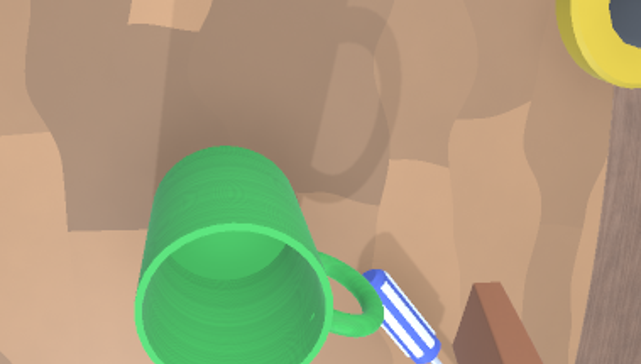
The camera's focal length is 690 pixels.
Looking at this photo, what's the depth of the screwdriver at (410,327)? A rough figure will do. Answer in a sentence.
The camera is separated from the screwdriver at (410,327) by 37 cm.
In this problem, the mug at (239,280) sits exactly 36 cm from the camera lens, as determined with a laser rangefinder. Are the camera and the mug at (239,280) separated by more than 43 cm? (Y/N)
N
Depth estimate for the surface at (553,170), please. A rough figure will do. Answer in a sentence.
The distance from the camera to the surface at (553,170) is 38 cm.
